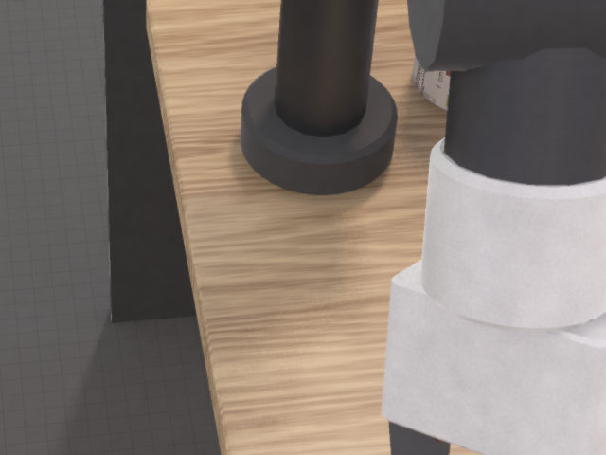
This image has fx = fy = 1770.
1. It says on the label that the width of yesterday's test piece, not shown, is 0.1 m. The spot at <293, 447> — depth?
Approximately 0.984 m.
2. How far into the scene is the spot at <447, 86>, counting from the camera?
The depth is 1.17 m.
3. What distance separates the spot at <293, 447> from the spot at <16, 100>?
~1.23 m
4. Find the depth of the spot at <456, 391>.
Its depth is about 0.618 m.
